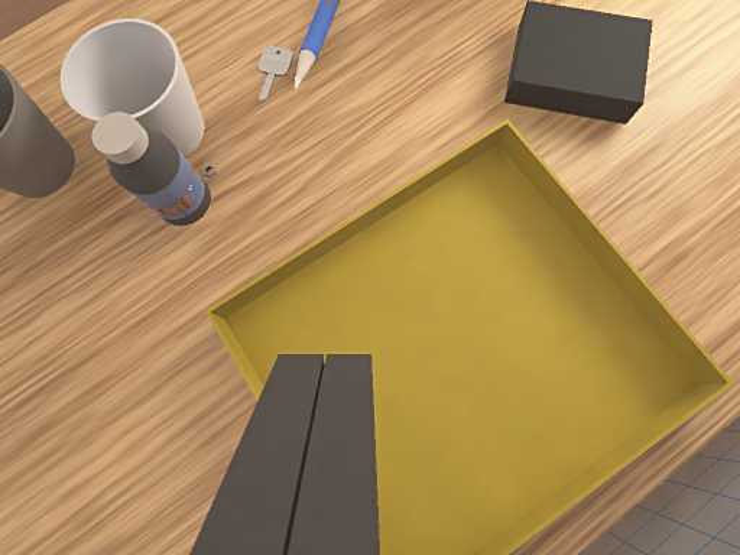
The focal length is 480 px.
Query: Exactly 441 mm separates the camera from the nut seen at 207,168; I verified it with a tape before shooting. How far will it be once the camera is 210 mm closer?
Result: 231 mm
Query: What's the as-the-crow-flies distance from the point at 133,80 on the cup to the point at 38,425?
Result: About 305 mm
